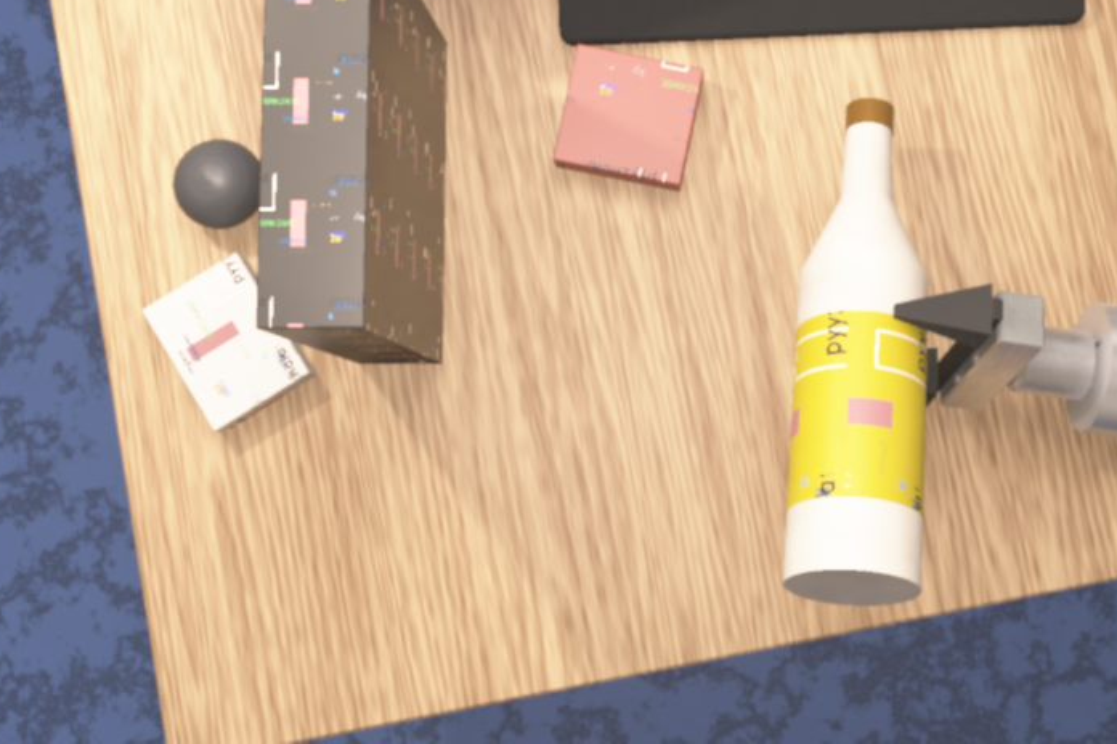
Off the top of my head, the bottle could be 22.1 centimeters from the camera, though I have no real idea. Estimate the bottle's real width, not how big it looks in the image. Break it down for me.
Distance from the camera ≈ 109.1 cm
Edge pixels: (797, 350), (927, 353)
Span in the image = √((927 - 797)² + (353 - 350)²) = 130 px
Focal length ≈ 1920 px
True span = distance from the camera · span in the image / focal length = 109.1 · 130 / 1920 = 7.4 cm
